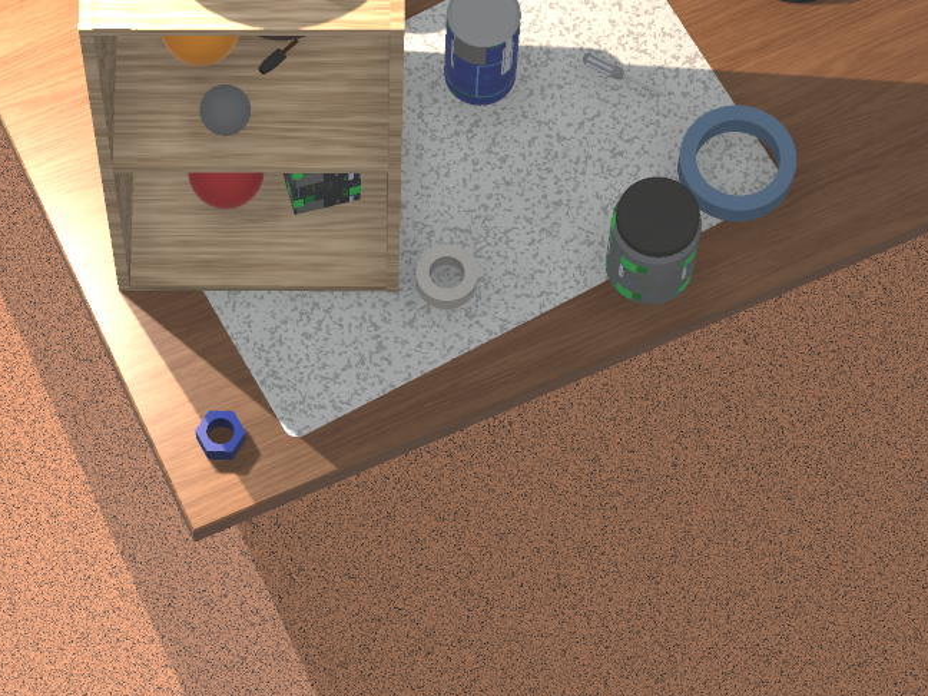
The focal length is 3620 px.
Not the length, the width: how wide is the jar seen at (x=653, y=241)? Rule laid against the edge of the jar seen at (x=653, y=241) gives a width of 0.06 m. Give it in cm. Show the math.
Physical size ~ 6.0 cm, as given
So the width is 6.0 cm.
